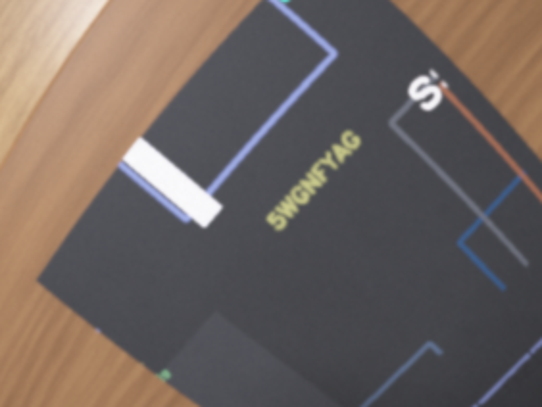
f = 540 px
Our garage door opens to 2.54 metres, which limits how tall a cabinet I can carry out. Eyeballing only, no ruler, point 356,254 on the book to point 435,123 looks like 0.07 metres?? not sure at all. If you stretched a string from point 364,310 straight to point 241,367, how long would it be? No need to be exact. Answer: 0.05 metres
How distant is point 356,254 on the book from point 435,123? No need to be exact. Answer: 0.05 metres
